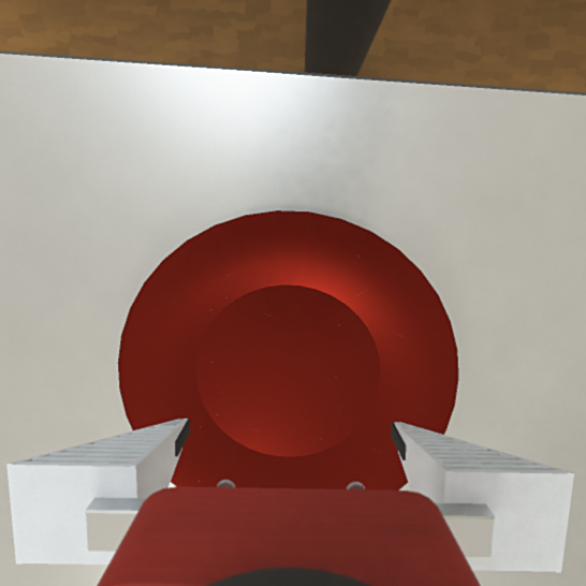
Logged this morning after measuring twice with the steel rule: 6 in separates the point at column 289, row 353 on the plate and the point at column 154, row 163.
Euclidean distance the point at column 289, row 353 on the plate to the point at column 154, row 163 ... 6 in
